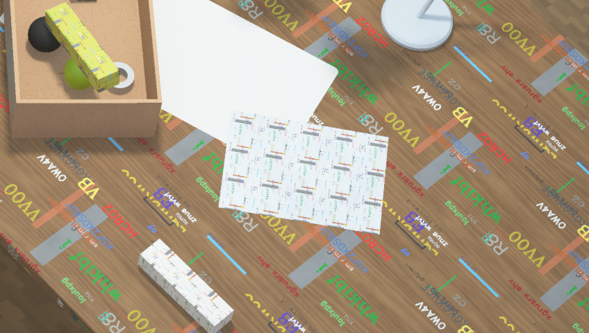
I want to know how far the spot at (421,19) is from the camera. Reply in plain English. The camera is 4.98 m from the spot at (421,19).
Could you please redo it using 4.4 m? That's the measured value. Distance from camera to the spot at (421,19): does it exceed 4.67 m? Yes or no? No
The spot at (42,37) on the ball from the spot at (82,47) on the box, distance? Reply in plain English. It comes to 0.1 m.
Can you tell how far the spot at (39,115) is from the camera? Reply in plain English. 4.12 m from the camera.
